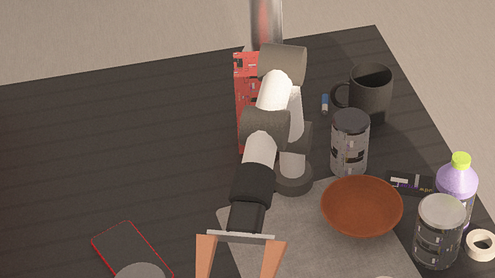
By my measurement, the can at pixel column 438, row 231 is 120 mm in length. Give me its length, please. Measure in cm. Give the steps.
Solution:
Real size = 12.0 cm (your figure)
There's nothing to calculate: the length is 12.0 cm.
